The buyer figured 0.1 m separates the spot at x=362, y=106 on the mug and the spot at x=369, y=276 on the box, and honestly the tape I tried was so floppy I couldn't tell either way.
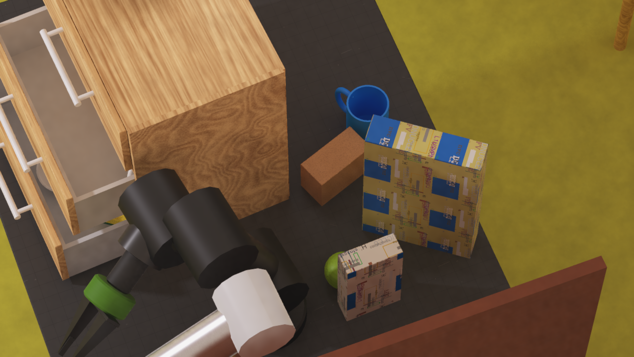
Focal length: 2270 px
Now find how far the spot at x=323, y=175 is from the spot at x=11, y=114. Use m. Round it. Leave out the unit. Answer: 0.6
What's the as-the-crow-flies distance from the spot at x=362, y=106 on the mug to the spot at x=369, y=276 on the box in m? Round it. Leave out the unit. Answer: 0.4
